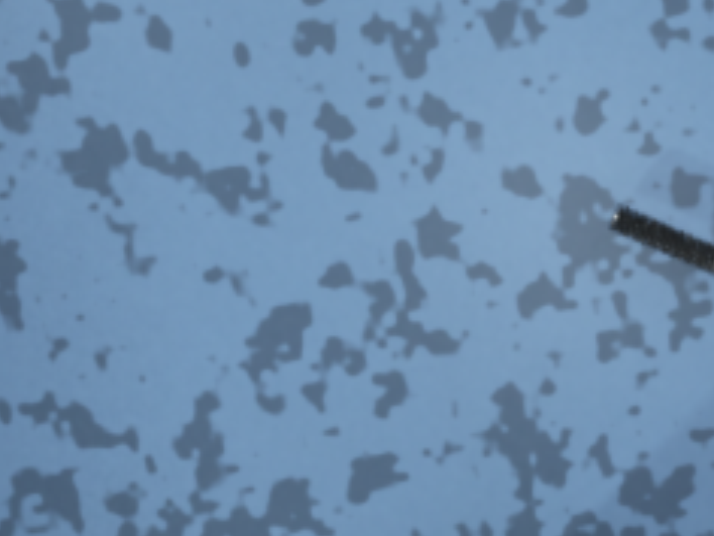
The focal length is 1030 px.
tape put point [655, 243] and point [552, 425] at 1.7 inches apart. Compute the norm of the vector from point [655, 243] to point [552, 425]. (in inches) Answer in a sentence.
I'll go with the given 1.7 inches.
